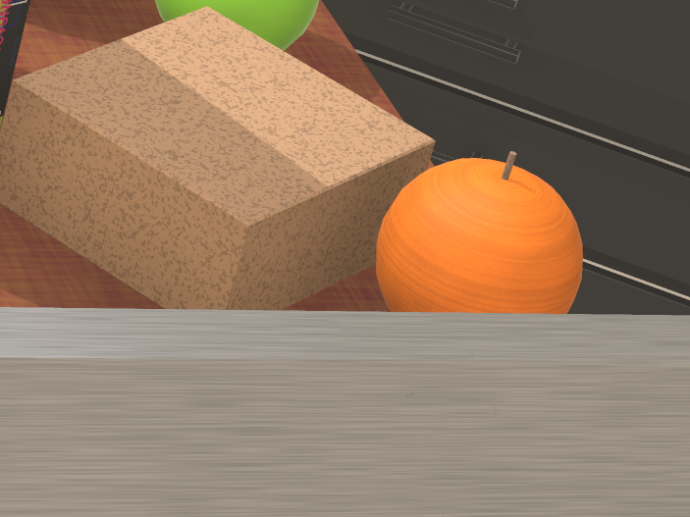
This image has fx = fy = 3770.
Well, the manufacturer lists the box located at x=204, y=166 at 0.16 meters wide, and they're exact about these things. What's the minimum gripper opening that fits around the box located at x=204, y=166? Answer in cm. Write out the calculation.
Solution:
Actual size = 16.0 cm (your figure)
There's nothing to calculate: the width is 16.0 cm.
